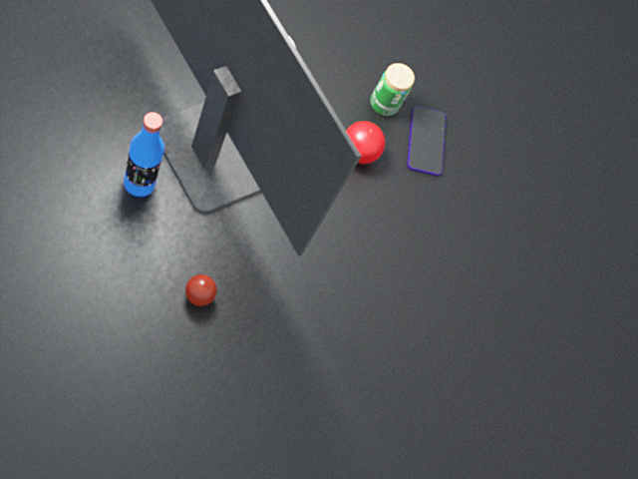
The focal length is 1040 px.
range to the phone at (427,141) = 217 cm
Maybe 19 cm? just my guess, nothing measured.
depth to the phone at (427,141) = 217 cm
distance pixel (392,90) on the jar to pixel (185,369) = 70 cm
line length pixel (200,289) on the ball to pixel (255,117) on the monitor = 33 cm
